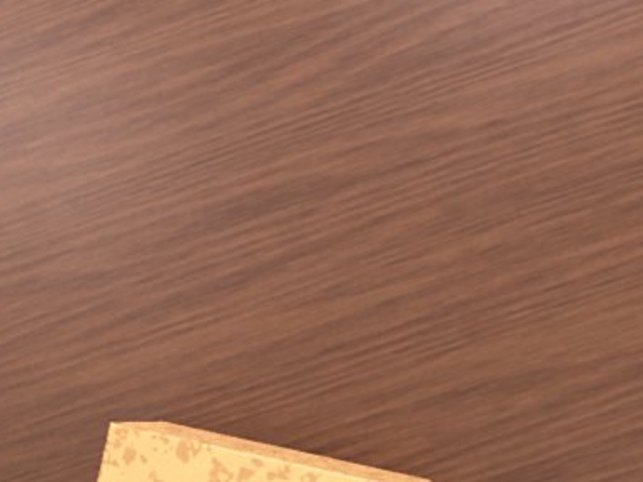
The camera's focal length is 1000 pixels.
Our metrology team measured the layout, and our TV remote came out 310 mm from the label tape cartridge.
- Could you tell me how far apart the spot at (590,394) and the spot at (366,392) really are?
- around 70 mm
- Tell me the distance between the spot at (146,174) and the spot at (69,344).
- around 64 mm
